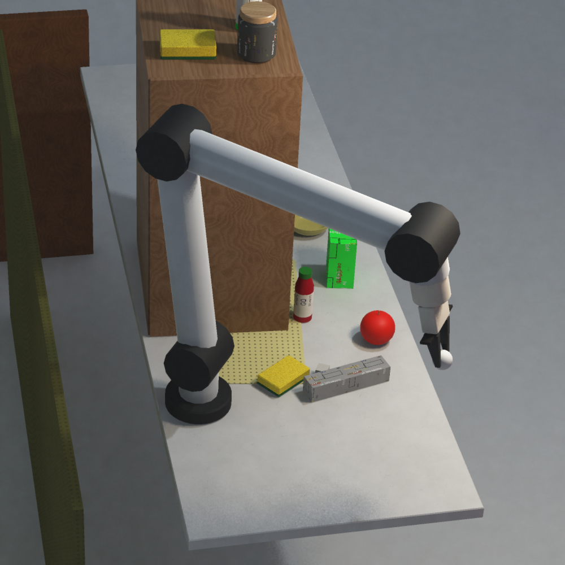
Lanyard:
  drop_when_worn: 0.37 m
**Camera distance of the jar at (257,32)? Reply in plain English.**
I'd say 3.78 m.

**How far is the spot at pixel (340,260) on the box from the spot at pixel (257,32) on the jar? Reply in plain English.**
Just about 0.7 m.

